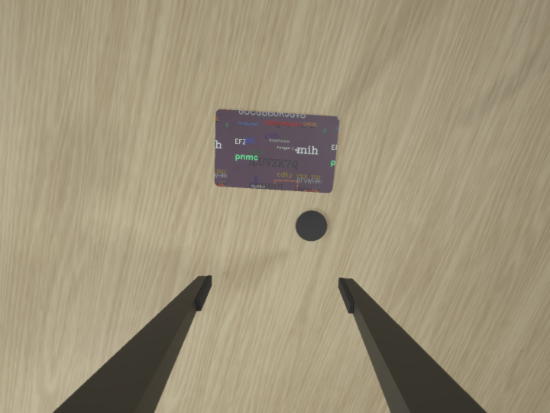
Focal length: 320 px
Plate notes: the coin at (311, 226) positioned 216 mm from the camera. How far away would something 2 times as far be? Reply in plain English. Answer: That comes to 432 mm.
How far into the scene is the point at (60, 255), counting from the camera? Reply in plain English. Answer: Depth: 225 mm.
